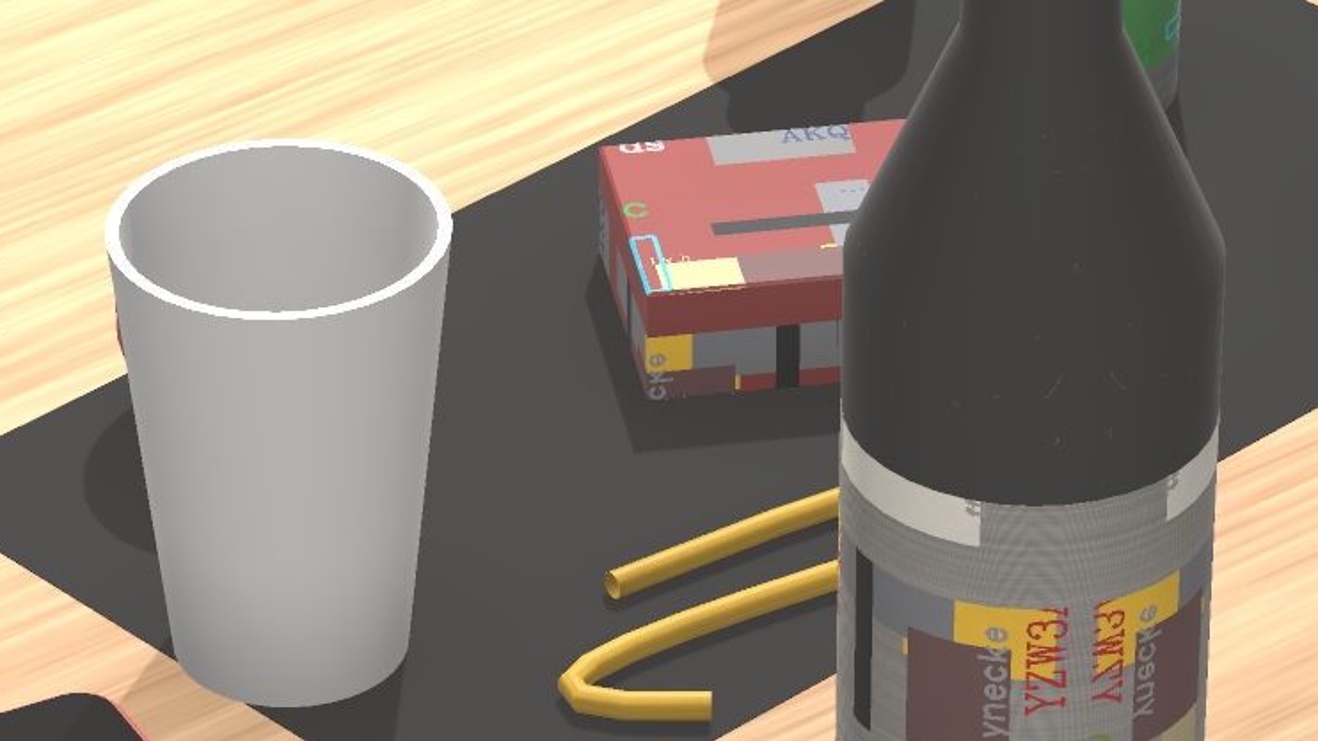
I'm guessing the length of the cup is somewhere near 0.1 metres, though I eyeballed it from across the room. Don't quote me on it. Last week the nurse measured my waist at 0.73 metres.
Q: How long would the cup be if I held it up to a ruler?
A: approximately 0.12 metres
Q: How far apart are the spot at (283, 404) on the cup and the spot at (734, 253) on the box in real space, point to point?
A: approximately 0.19 metres
